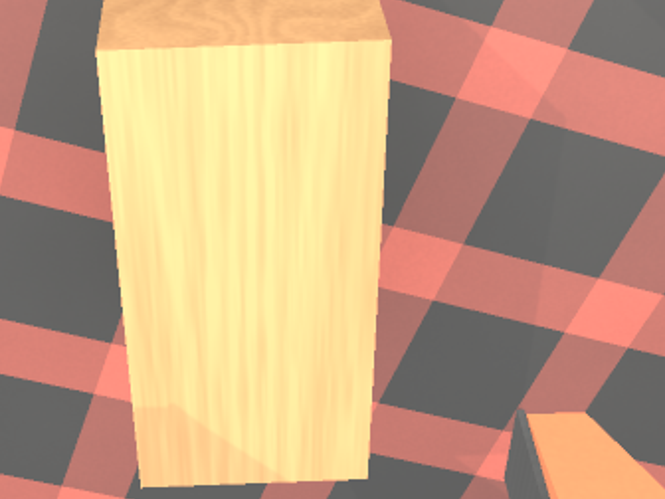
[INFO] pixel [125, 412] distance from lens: 22.2 centimetres.
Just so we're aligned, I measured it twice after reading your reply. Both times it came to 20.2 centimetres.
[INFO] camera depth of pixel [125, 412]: 20.2 centimetres.
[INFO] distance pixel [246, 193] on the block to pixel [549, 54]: 5.8 centimetres.
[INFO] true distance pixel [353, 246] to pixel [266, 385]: 2.4 centimetres.
